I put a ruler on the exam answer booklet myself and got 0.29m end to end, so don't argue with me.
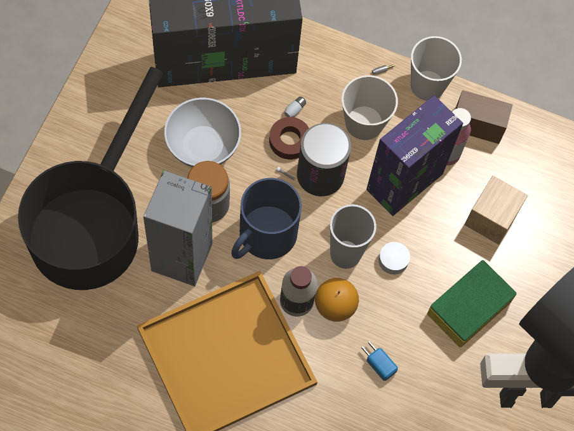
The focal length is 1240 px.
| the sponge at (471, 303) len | 0.12m. |
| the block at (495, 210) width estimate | 0.06m. |
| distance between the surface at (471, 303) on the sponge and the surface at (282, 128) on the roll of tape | 0.4m. |
